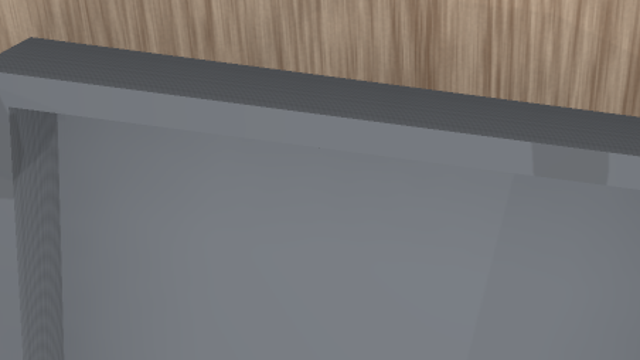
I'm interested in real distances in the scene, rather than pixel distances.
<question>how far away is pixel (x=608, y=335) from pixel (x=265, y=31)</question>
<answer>11.8 centimetres.</answer>
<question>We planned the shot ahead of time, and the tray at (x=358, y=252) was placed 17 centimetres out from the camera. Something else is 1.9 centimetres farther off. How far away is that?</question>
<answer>18.9 centimetres.</answer>
